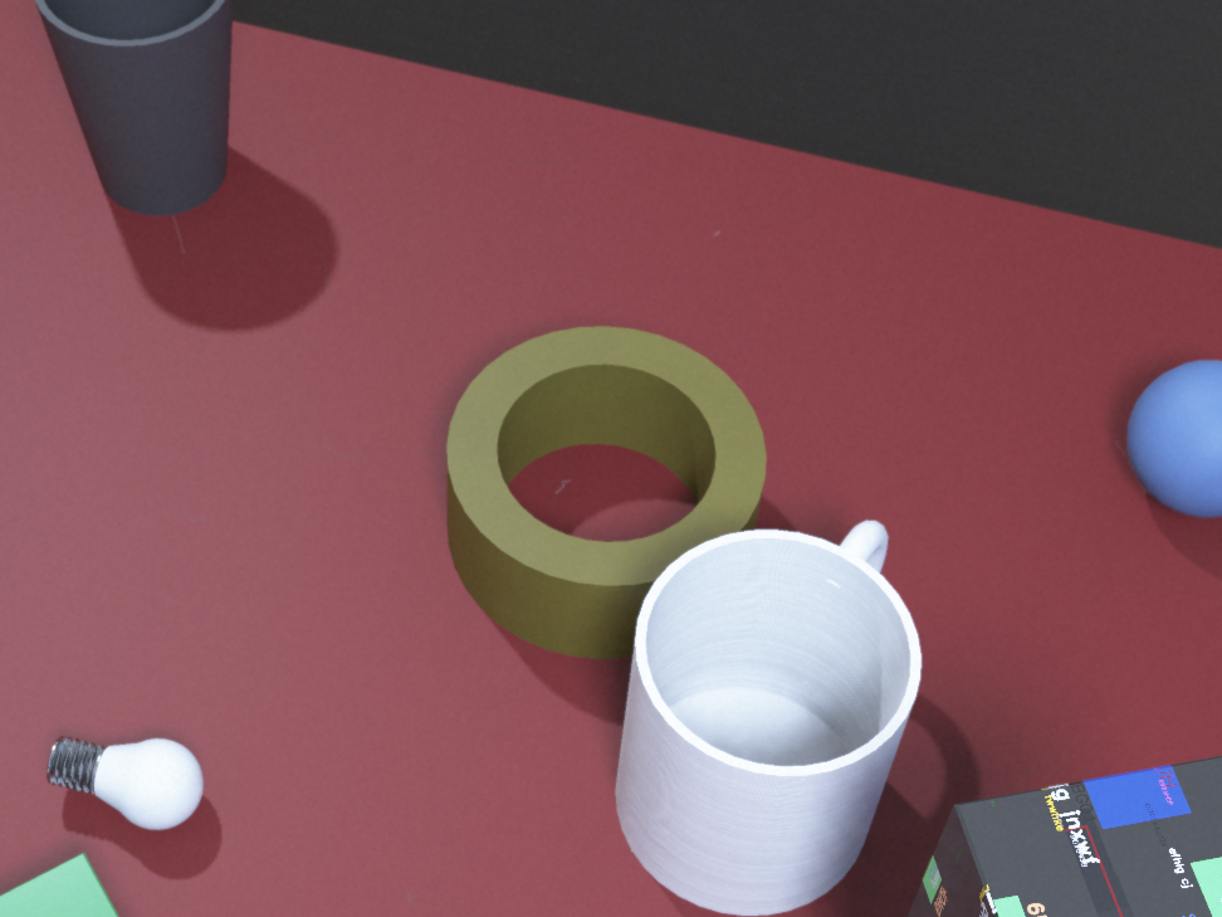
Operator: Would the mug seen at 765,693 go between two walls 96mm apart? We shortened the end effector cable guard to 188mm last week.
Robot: yes
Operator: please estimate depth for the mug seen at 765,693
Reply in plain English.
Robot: Somewhere near 755mm.
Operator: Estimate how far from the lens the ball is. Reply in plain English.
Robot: Maybe 762mm.
